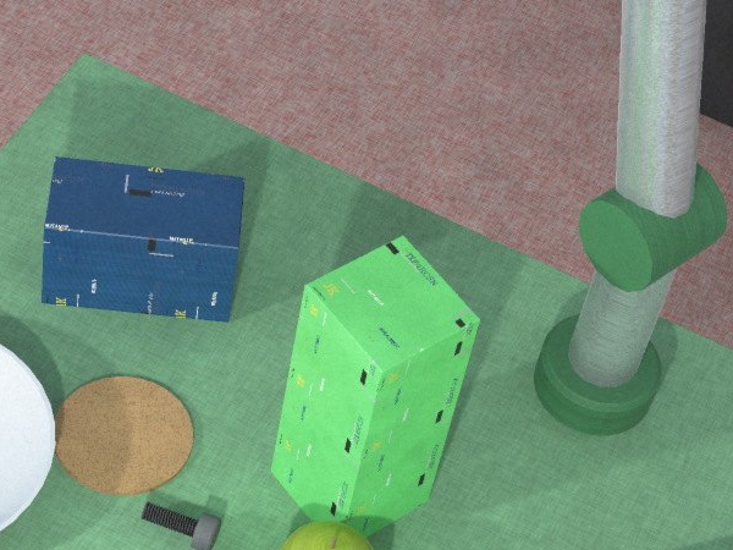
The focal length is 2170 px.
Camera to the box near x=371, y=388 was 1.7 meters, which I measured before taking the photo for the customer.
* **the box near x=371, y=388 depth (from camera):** 1.7 meters.
